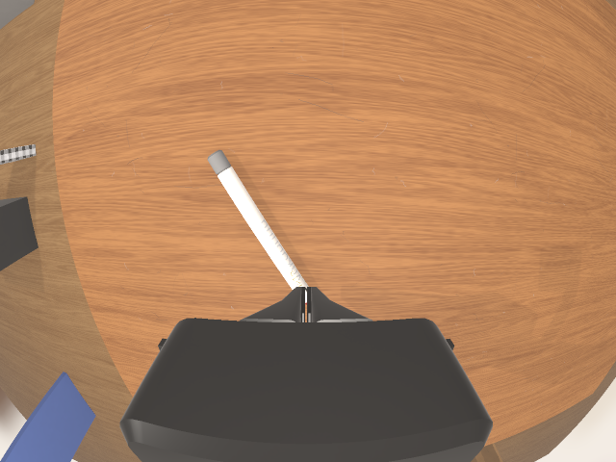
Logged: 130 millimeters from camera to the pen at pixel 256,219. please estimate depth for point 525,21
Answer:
96 millimeters
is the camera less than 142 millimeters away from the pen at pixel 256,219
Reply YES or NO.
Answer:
YES
